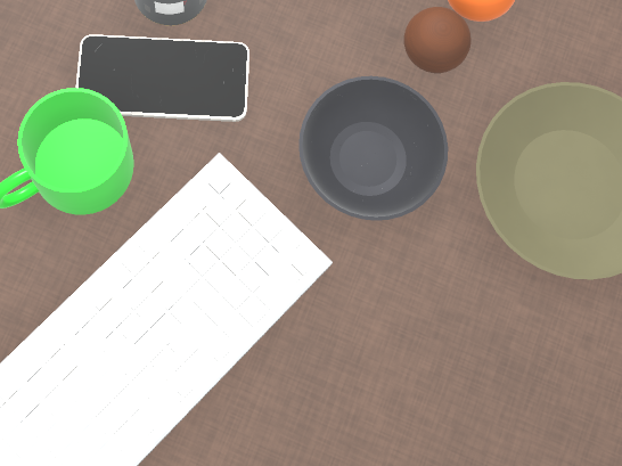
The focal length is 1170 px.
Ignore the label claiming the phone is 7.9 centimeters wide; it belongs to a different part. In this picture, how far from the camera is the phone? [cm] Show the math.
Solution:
Actual size ≈ 6.9 cm
Opposite edges: (160, 118), (164, 39)
Size in the image = sqrt((164 - 160)^2 + (118 - 39)^2) = 79 px
Depth = focal length * actual size / size in the image = 1170 * 6.9 / 79 = 102.2 cm
